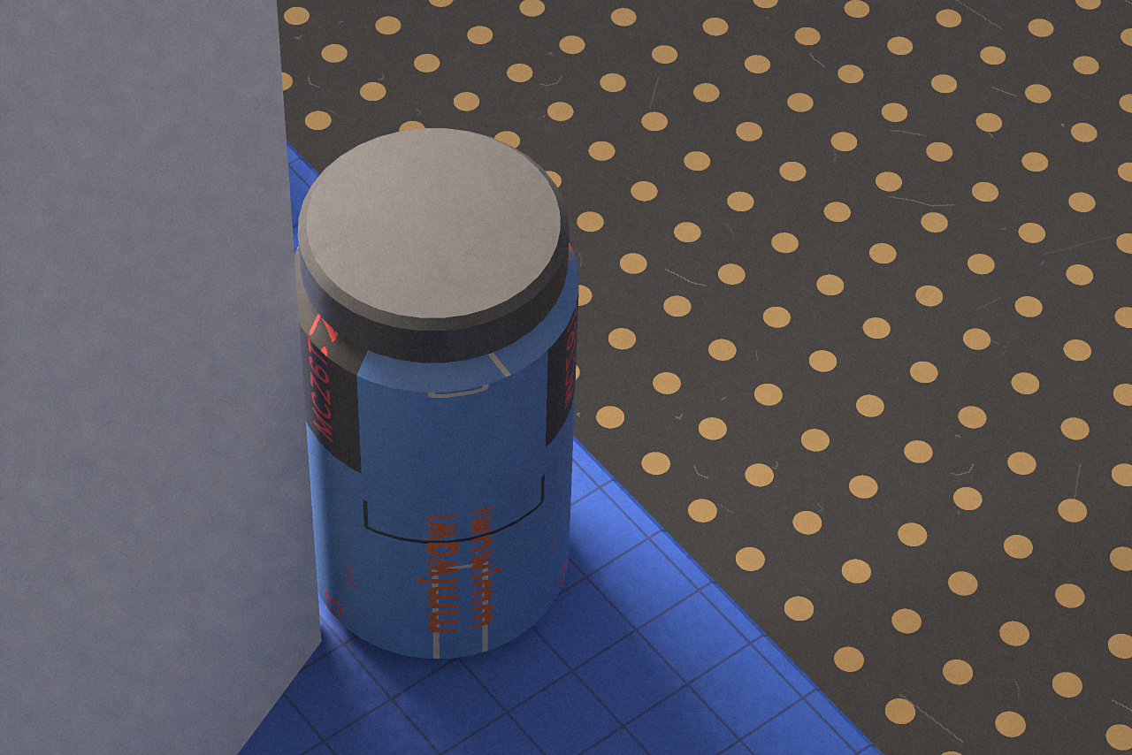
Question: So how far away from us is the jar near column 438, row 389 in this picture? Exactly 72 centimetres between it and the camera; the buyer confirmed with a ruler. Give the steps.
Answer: Depth: about 72.0 cm (from the question)
So the depth is 72.0 cm.
